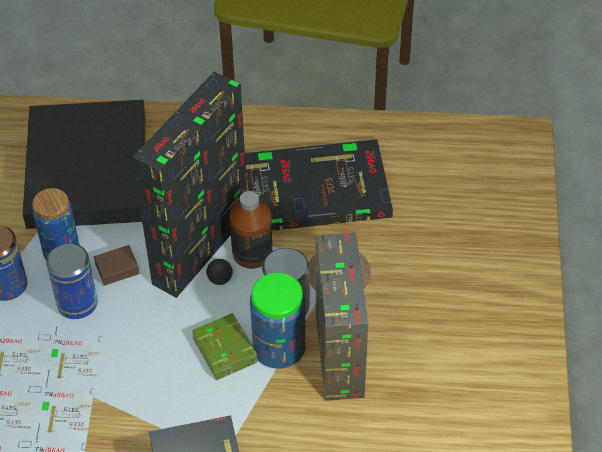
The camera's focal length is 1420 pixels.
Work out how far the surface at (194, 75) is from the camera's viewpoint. 3.83 meters
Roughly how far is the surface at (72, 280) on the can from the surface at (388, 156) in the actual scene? 0.62 meters
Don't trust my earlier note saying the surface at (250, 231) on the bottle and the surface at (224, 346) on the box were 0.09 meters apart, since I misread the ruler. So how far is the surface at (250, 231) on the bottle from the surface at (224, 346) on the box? 0.19 meters
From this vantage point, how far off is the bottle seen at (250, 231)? 2.26 meters
